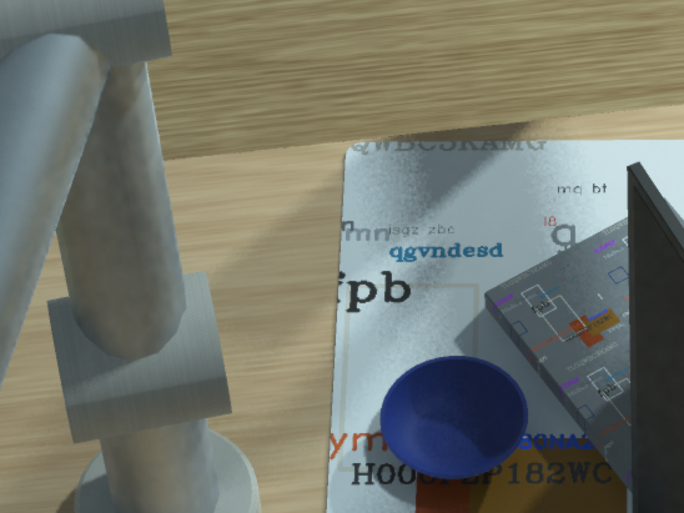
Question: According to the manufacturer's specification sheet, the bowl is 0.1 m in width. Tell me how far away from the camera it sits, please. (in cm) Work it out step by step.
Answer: True size = 10.0 cm, as given
Edges: (380, 417), (527, 417)
Size in pixels = 527 − 380 = 147 px
Focal length ≈ 3920 px
Distance = focal length × true size ÷ size in pixels = 3920 × 10.0 ÷ 147 = 266.7 cm
